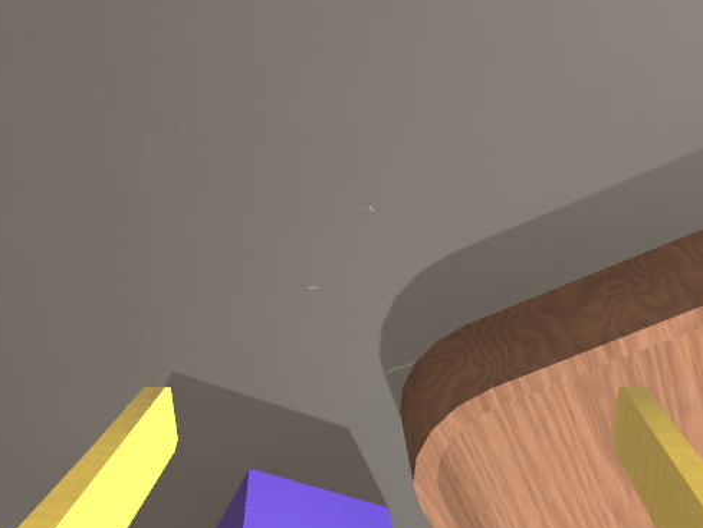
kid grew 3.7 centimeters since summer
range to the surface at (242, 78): 15.7 centimeters
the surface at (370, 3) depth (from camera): 15 centimeters
